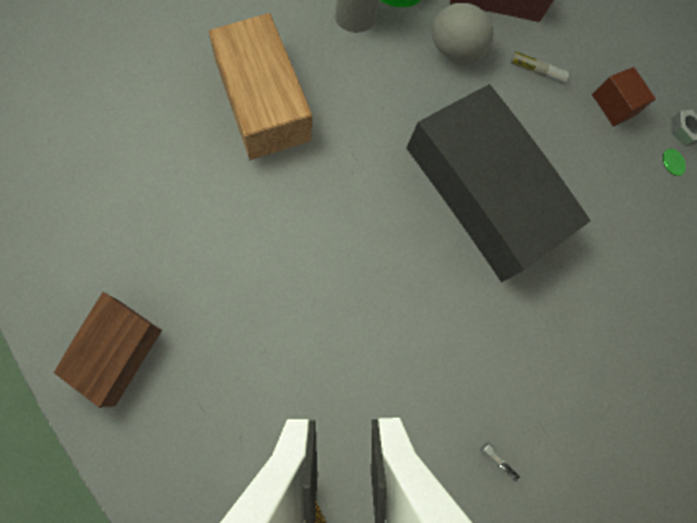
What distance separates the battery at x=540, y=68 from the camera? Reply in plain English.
About 0.366 meters.
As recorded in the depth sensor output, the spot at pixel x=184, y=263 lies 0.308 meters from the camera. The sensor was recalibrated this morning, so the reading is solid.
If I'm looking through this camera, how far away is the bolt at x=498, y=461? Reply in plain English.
Depth: 0.292 meters.
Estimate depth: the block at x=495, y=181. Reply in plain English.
That's 0.299 meters.
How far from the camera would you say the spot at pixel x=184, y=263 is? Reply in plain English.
That's 0.308 meters.
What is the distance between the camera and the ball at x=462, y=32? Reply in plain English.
The depth is 0.321 meters.
